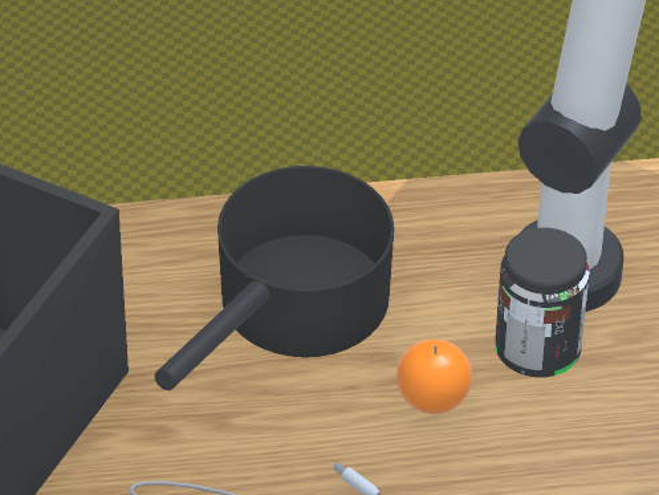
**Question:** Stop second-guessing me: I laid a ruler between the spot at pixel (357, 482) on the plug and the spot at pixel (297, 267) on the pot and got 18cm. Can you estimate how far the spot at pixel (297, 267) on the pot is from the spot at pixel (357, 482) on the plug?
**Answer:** 18cm

